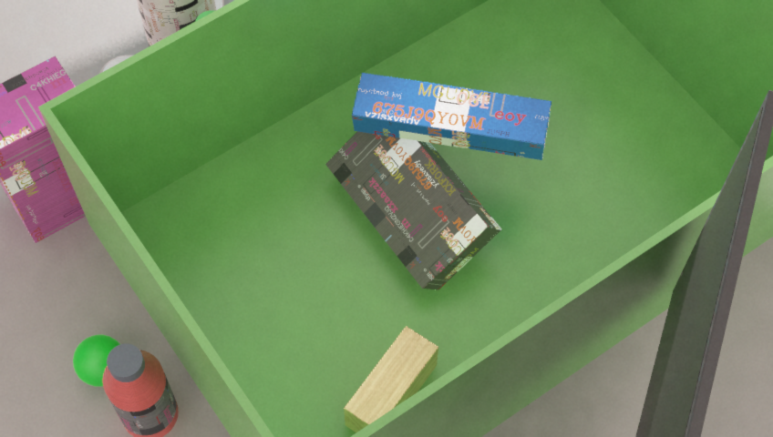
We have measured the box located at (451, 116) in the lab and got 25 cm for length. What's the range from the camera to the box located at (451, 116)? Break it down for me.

Real span = 25.0 cm (given)
Endpoints: (355, 101), (547, 130)
Span in pixels = √((547 - 355)² + (130 - 101)²) = 194 px
Focal length ≈ 1310 px
Distance from the camera = focal length × real span / span in pixels = 1310 × 25.0 / 194 = 168.8 cm
